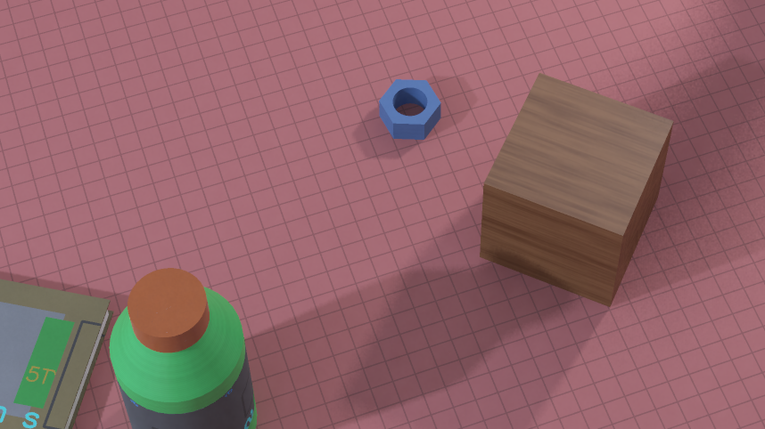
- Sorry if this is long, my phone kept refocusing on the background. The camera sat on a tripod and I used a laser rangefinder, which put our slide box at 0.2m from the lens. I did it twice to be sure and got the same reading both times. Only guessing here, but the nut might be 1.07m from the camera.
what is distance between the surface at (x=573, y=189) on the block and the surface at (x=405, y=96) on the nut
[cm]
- 12.9 cm
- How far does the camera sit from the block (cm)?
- 77.5 cm
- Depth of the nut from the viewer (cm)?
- 87 cm
